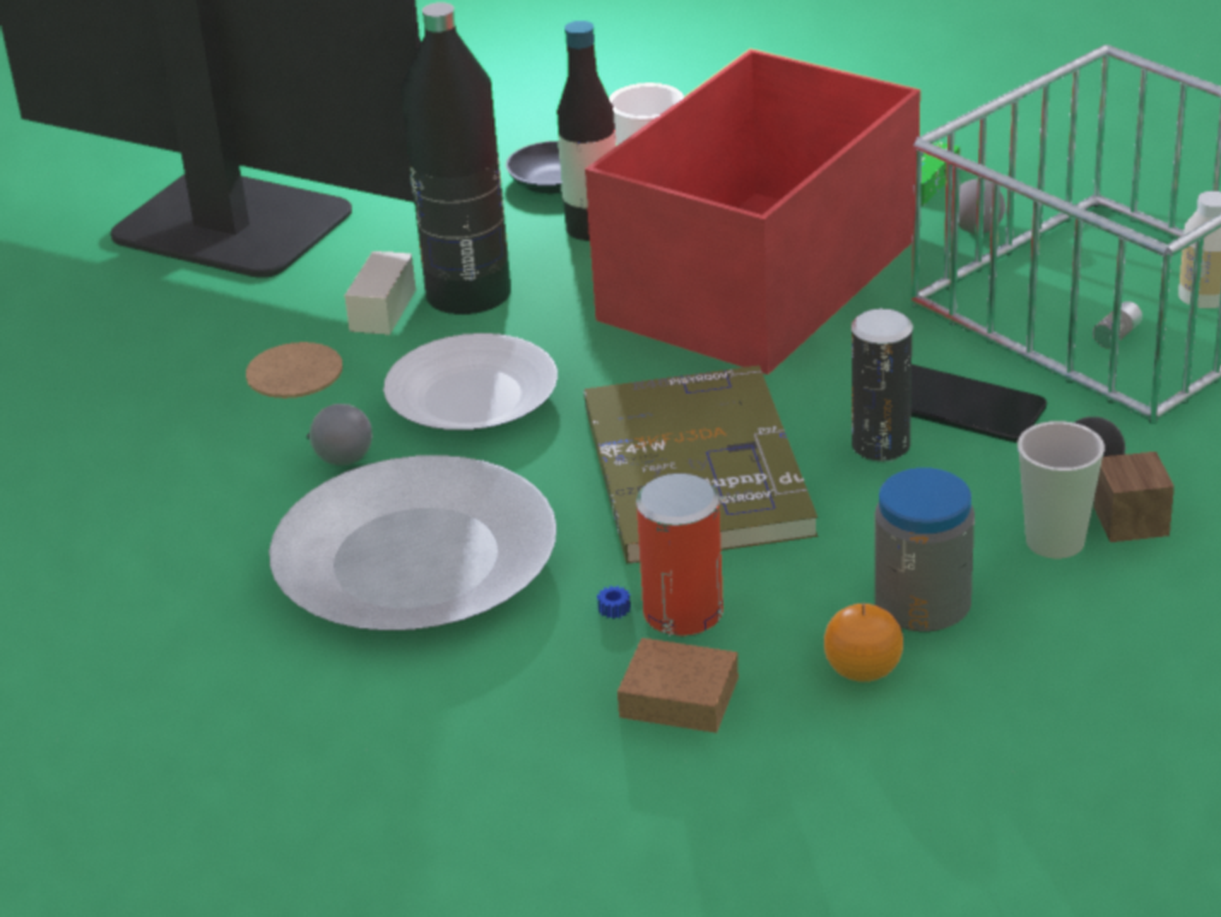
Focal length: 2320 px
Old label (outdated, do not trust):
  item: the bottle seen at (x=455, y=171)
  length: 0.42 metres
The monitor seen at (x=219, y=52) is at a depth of 2.36 metres.
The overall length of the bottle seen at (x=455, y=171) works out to 0.32 metres.
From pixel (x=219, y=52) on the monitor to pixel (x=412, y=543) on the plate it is 0.64 metres.
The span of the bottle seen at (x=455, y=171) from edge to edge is 0.09 metres.
